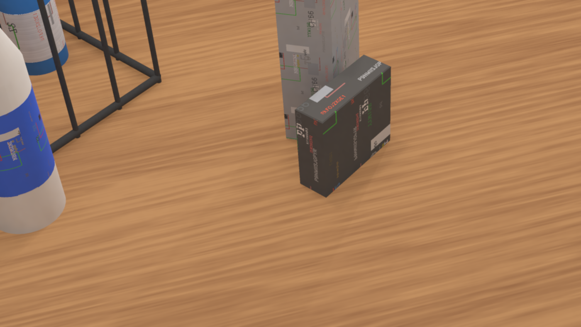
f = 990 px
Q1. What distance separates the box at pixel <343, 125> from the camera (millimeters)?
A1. about 741 millimeters

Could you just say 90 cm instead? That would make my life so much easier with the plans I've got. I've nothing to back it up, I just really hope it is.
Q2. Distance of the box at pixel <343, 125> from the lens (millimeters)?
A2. about 741 millimeters

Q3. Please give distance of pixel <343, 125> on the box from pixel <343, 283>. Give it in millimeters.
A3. about 121 millimeters

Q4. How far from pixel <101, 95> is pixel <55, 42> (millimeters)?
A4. about 69 millimeters

